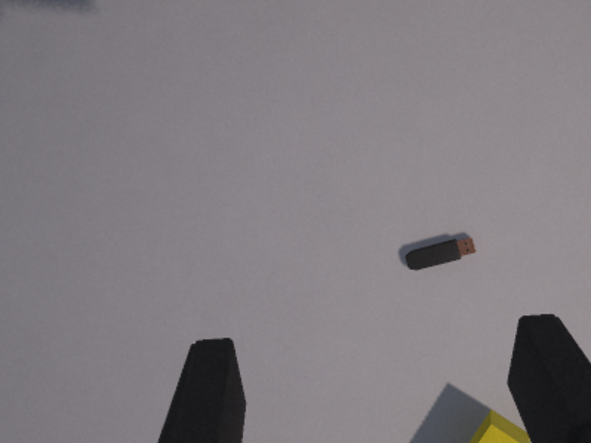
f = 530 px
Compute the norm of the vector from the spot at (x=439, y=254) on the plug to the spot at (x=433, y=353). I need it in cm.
8 centimeters
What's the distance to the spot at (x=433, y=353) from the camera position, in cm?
41 centimeters
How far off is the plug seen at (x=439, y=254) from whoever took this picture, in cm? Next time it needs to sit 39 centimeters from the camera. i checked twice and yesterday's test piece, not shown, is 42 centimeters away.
40 centimeters
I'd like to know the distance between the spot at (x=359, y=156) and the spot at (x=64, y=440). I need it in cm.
40 centimeters
